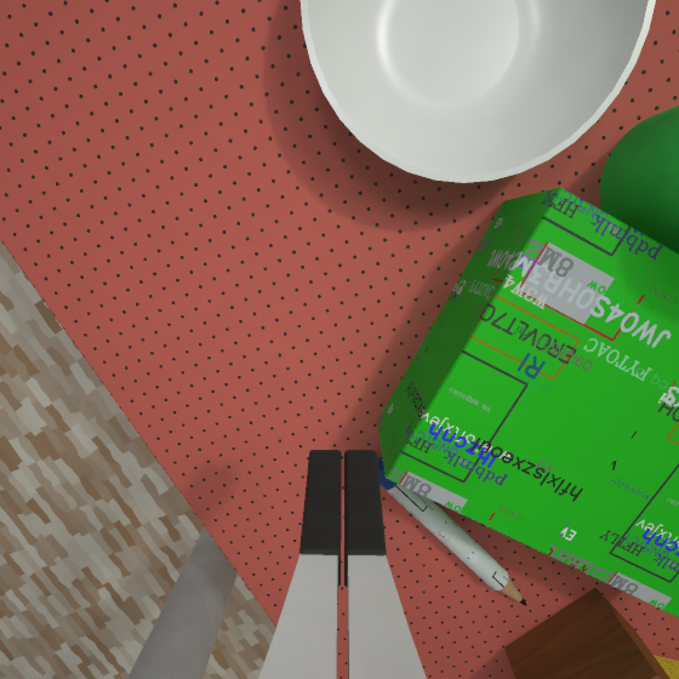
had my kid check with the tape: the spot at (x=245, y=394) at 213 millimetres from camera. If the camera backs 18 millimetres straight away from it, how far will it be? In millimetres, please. 231
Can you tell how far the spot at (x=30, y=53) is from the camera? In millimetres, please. 180
